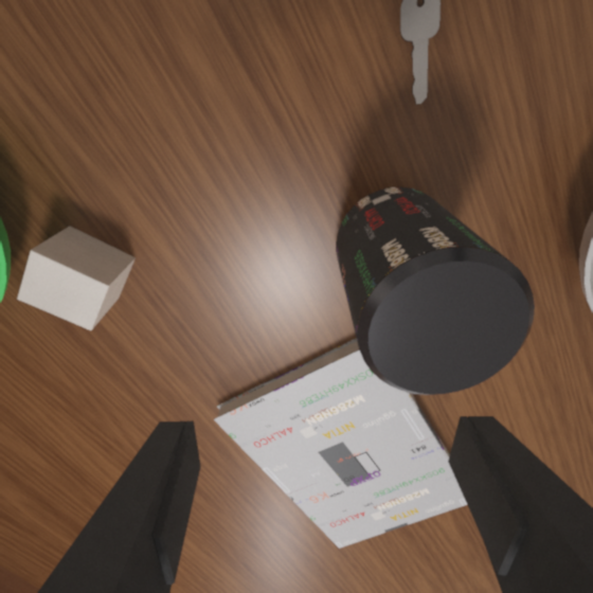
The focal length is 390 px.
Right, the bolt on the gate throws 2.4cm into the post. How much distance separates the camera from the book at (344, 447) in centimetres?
32.9 centimetres
